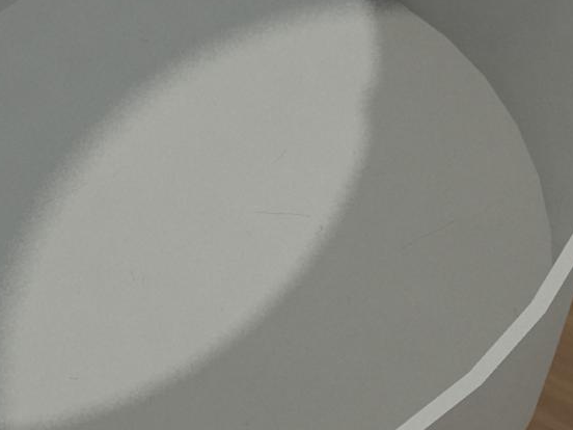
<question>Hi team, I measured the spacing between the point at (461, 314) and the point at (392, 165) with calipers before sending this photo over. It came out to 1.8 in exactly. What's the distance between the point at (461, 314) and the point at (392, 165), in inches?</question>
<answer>1.8 in</answer>
